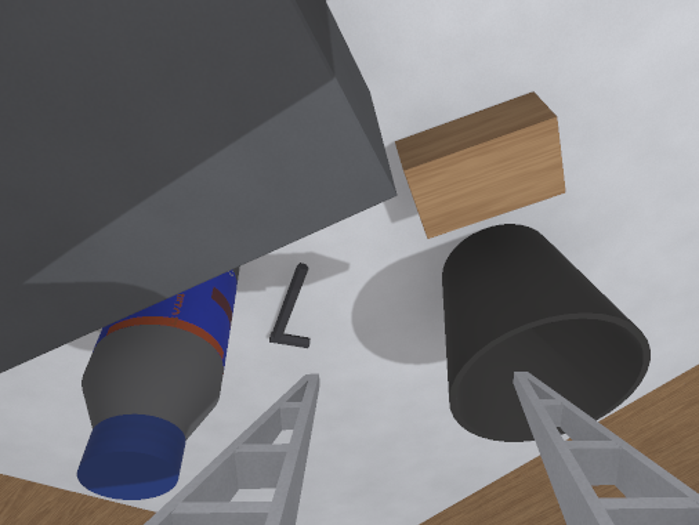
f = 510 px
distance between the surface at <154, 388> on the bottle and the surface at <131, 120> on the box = 92mm
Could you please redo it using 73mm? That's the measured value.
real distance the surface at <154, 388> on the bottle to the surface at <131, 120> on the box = 73mm
